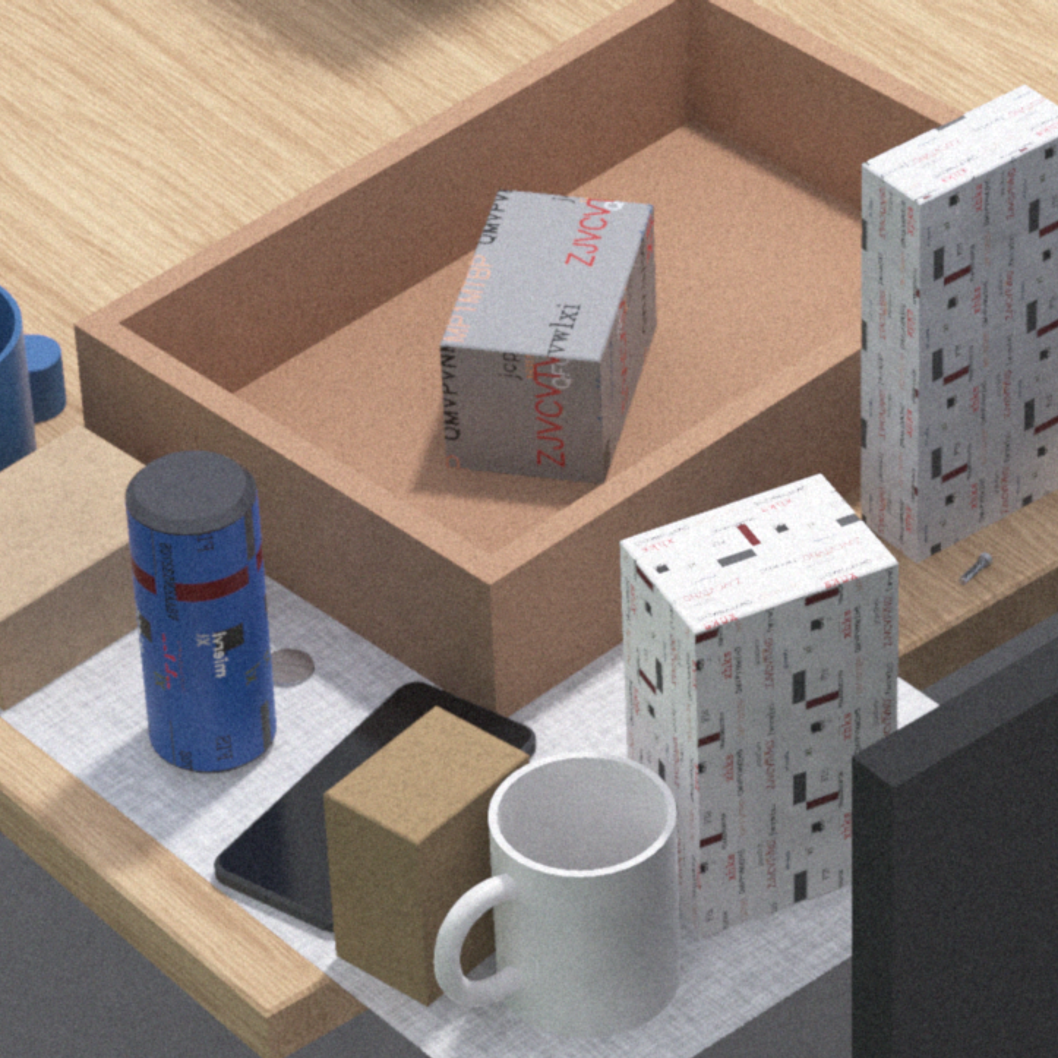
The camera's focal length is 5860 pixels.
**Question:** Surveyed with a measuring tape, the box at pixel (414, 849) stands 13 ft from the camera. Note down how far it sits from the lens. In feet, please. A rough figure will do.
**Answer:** 13 ft

